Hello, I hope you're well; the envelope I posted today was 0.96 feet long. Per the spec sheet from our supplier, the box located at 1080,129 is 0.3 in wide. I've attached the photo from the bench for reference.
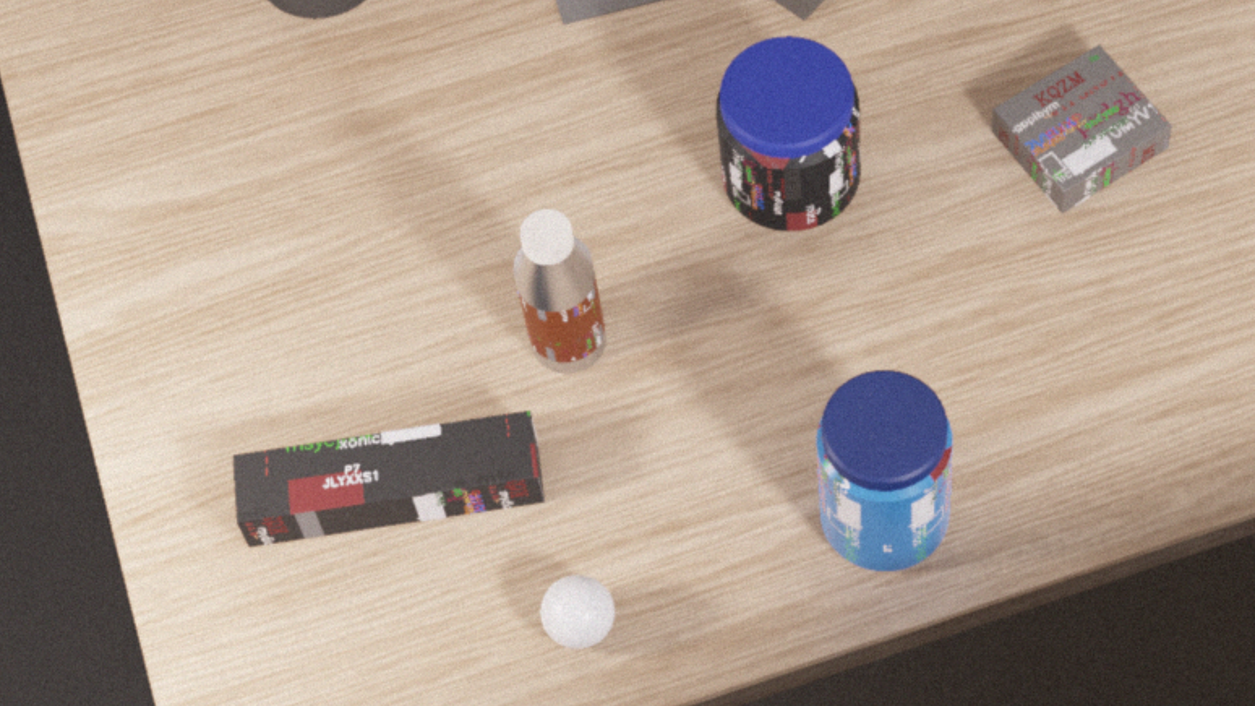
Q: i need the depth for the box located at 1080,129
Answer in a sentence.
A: It's roughly 5.9 feet from the lens.
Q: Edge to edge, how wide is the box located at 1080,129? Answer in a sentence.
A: That 0.3 in doesn't fit this picture. I'd estimate 0.3 feet.
